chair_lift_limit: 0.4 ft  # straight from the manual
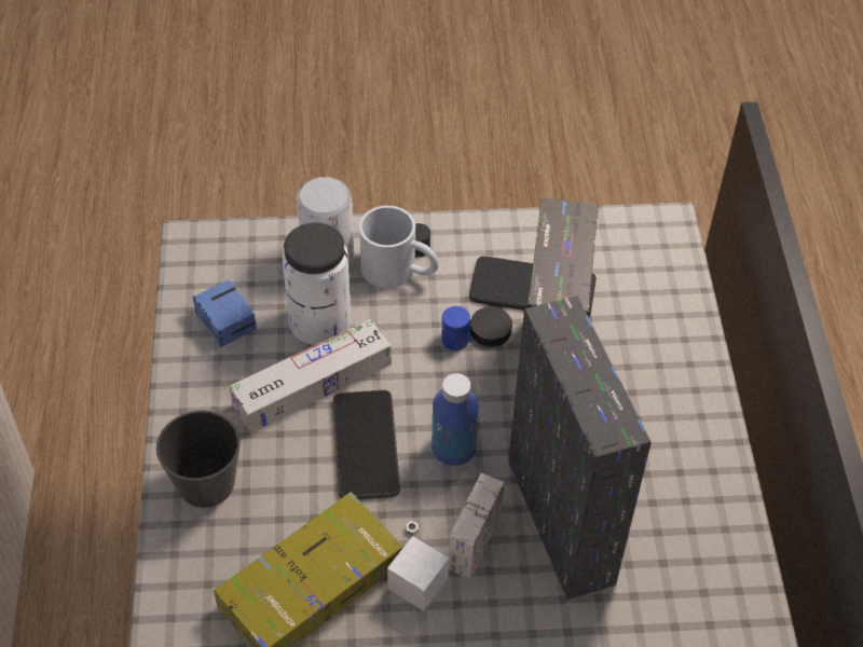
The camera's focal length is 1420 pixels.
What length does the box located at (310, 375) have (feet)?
Approximately 0.6 ft.

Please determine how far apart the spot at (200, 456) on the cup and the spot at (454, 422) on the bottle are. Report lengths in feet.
Close to 1 ft.

